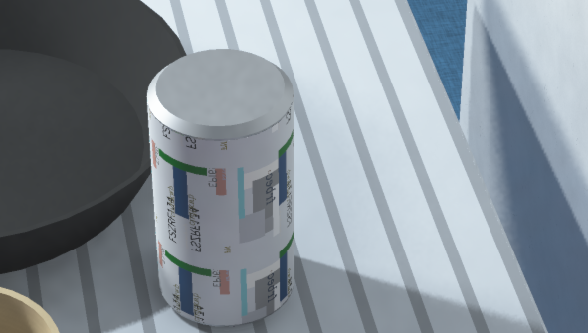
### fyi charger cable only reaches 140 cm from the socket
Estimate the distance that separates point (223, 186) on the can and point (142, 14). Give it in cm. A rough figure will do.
22 cm

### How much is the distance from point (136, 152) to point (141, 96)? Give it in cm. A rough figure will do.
4 cm

